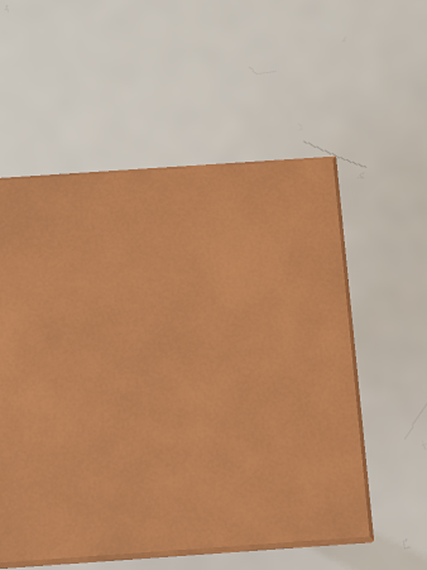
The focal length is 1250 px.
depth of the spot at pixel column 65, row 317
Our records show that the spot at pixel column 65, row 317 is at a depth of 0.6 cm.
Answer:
About 28.3 cm, going by the photo. Is 0.6 cm a typo?
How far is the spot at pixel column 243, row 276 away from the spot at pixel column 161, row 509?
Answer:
I get 5.6 cm.
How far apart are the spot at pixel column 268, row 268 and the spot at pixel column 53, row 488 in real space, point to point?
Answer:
Estimated: 6.9 cm.
